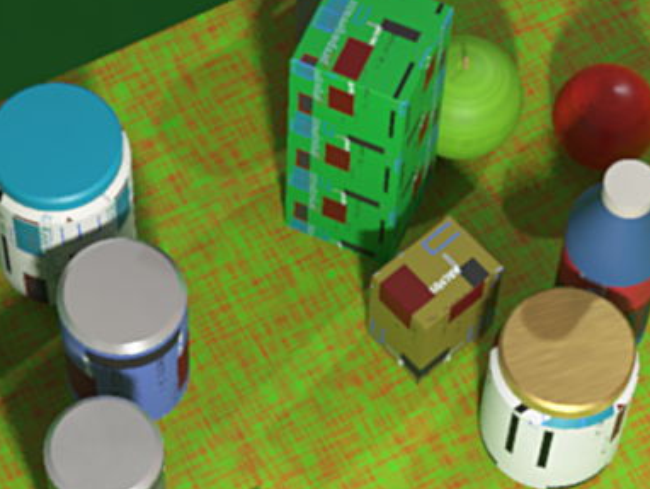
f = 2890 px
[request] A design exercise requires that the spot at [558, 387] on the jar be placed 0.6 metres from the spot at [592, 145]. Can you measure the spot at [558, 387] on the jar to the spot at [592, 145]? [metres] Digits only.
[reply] 0.2
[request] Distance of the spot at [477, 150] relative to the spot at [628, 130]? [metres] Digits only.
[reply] 0.1
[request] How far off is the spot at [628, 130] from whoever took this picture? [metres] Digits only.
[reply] 1.8
